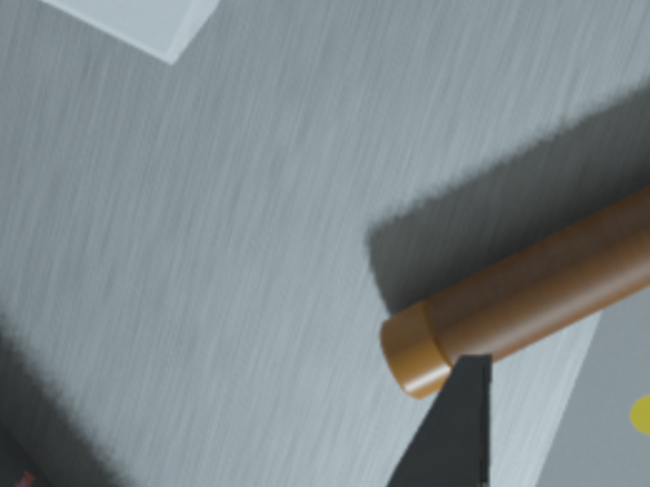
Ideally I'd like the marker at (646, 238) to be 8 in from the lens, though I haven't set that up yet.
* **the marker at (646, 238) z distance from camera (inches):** 9
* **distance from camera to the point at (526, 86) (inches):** 9
